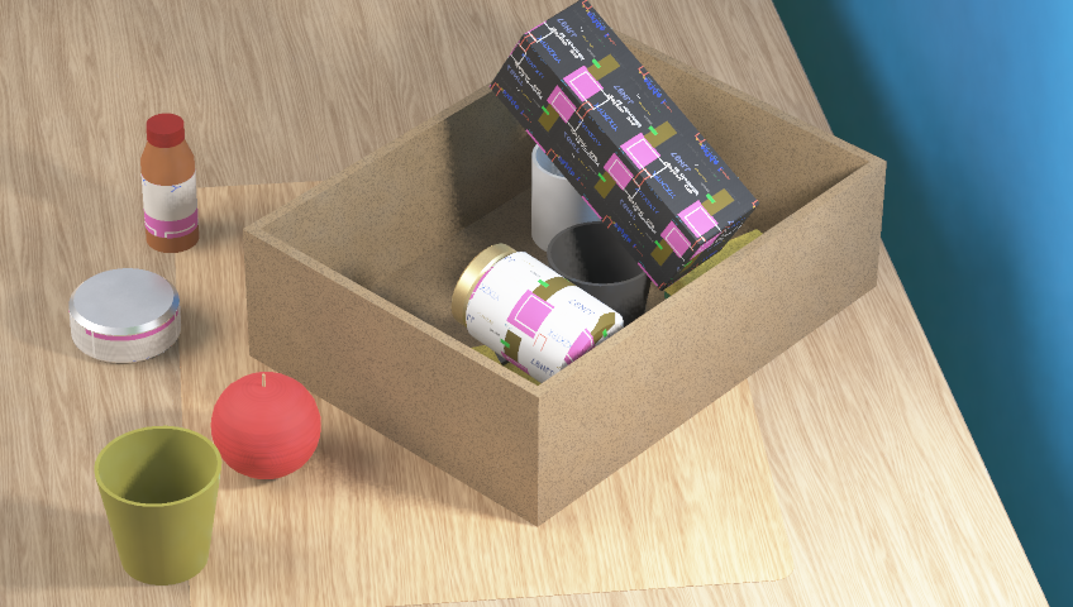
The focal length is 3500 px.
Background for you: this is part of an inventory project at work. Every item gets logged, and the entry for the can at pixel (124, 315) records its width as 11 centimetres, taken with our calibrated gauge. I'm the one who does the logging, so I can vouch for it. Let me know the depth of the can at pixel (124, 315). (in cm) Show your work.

Real span = 11.0 cm (from the question)
Edges: (70, 321), (179, 311)
Apparent span = √((179 − 70)² + (321 − 311)²) = 109 px
Depth = focal length × real span / apparent span = 3500 × 11.0 / 109 = 353.2 cm
